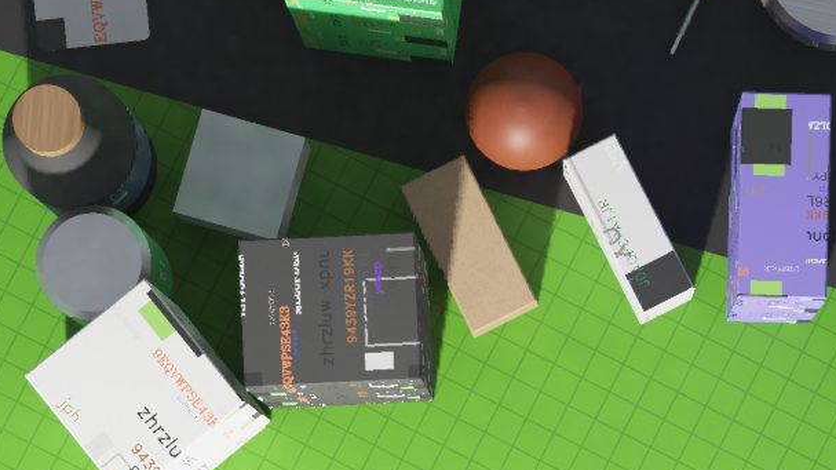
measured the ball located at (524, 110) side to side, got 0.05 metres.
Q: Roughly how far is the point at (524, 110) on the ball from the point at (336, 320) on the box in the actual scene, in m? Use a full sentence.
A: The vector from the point at (524, 110) on the ball to the point at (336, 320) on the box has a length of 0.18 metres.
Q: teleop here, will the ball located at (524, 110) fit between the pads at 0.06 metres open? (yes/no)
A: yes
